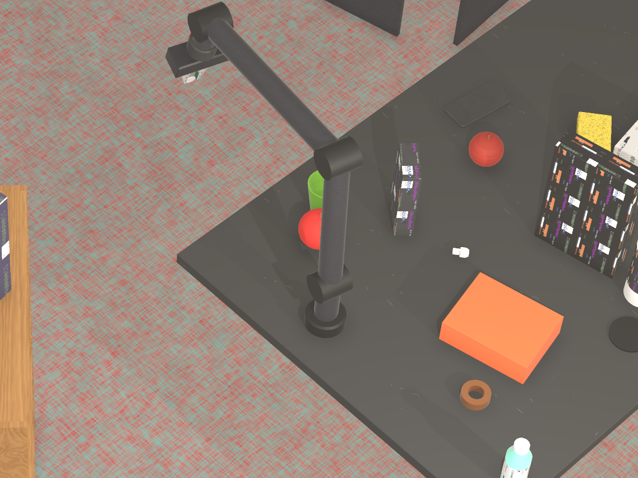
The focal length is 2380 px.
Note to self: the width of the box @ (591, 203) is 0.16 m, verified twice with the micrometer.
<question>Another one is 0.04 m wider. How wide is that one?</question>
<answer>0.2 m</answer>
